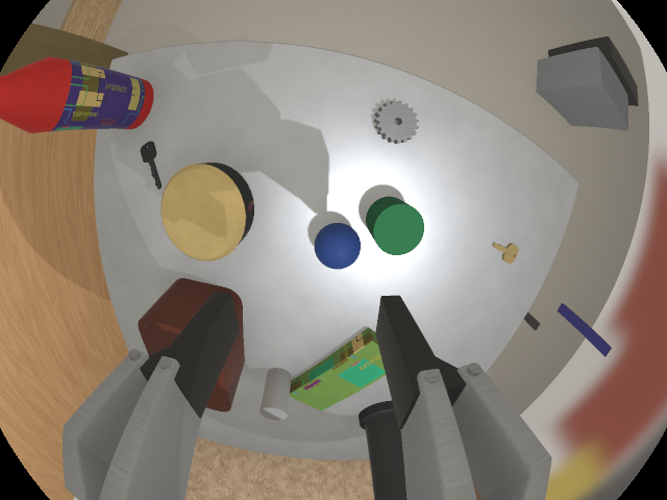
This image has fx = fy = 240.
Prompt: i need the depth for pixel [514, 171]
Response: 197 mm.

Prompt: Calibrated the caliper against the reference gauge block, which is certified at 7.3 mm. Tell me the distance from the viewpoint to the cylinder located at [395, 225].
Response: 180 mm.

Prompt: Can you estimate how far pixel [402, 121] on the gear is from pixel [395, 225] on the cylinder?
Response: 89 mm.

